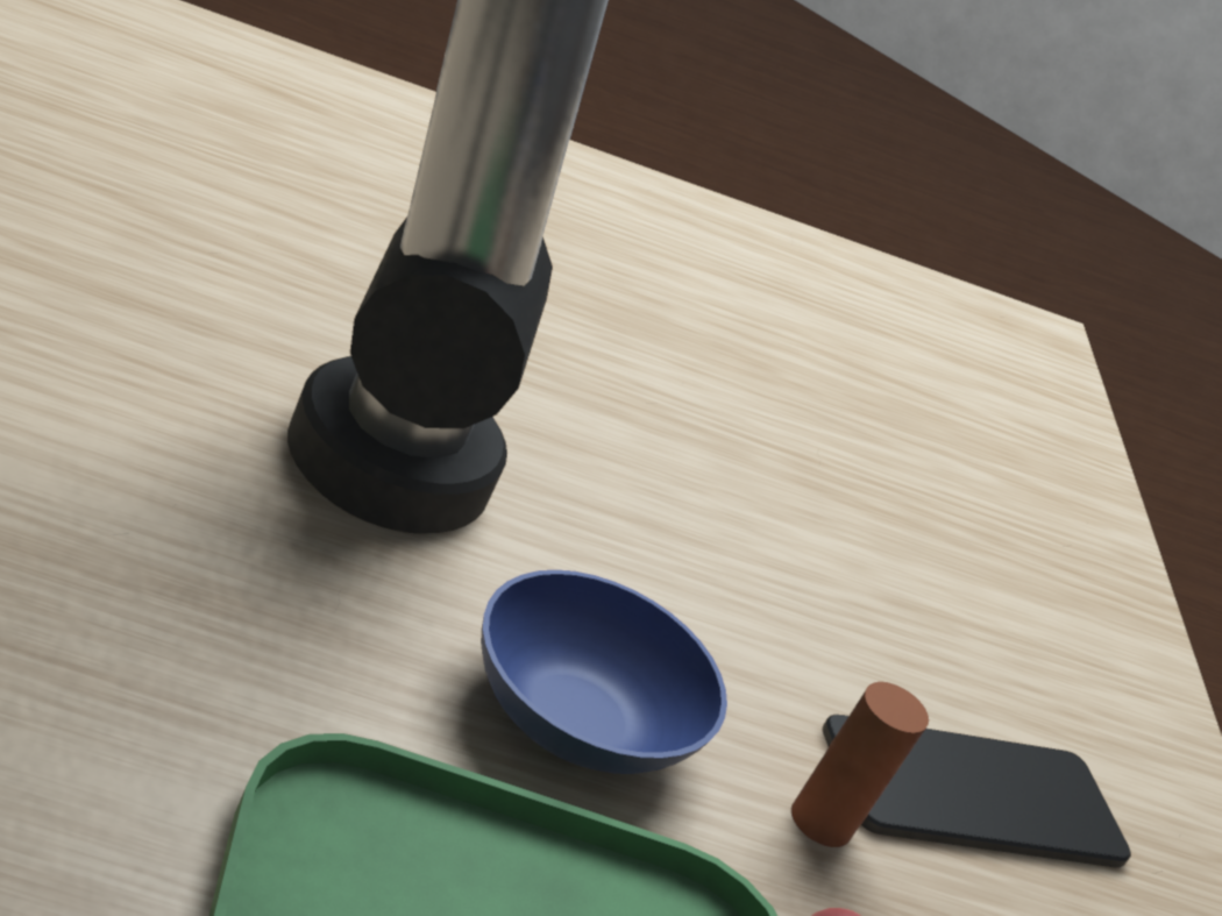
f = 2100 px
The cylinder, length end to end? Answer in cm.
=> About 8.7cm
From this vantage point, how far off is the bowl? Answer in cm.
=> About 105.2cm
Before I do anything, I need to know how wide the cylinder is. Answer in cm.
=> About 3.2cm
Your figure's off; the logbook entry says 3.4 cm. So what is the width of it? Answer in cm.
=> 3.4cm
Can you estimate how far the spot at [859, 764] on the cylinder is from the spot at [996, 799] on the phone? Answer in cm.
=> About 13.9cm
